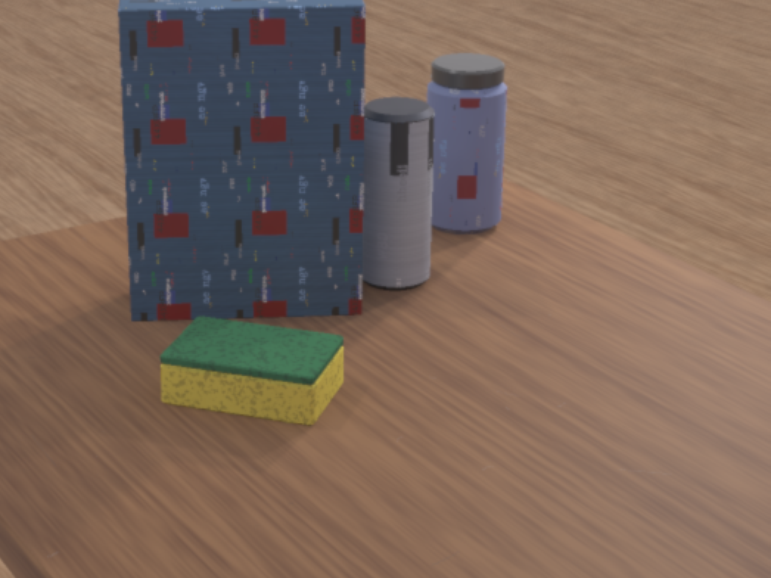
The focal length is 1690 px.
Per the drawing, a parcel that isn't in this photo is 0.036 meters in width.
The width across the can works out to 0.049 meters.
